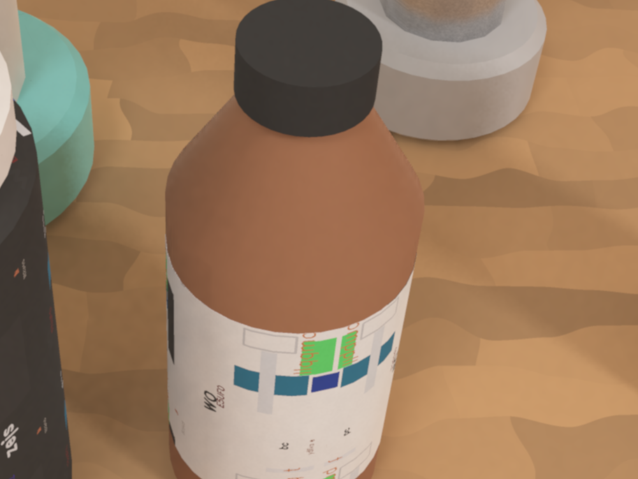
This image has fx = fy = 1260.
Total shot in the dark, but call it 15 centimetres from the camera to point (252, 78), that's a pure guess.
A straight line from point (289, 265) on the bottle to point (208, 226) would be 2 centimetres long.
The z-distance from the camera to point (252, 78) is 25.1 centimetres.
